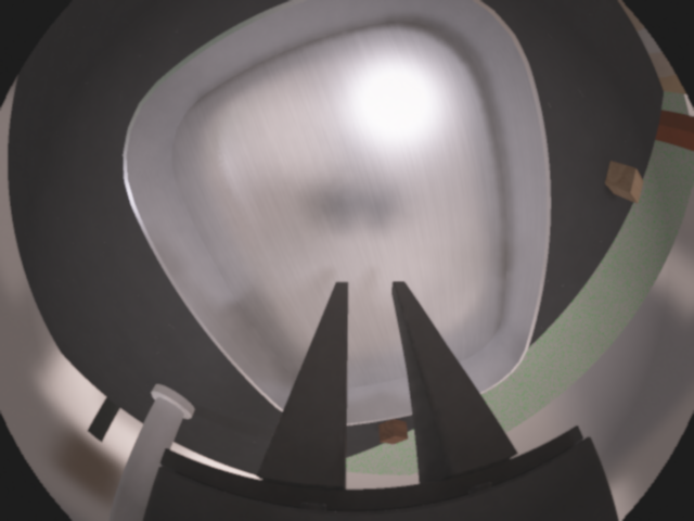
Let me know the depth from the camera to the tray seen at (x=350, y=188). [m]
Looks like 0.139 m.
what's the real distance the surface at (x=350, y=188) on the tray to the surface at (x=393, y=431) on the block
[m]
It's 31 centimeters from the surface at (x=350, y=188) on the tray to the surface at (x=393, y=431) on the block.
0.31 m
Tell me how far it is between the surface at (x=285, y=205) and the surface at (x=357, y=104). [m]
Straight line: 0.076 m.
